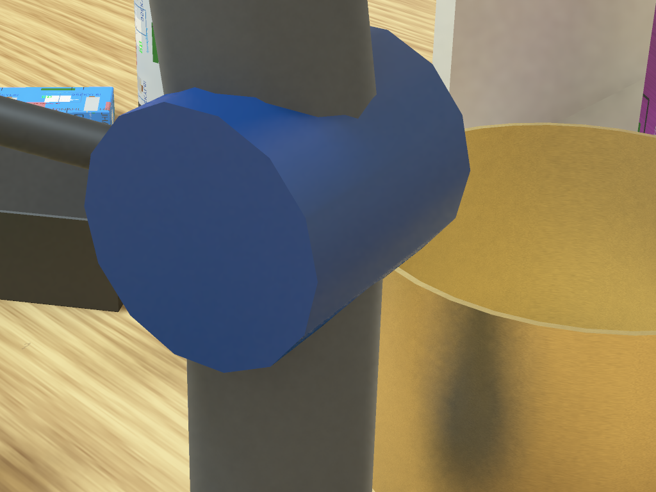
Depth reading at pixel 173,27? 382 mm.
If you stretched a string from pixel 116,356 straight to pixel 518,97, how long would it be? 341 mm.
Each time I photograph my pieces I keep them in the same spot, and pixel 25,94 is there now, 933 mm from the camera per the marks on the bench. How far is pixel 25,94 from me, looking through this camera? 933 mm.
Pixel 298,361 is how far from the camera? 416 mm.
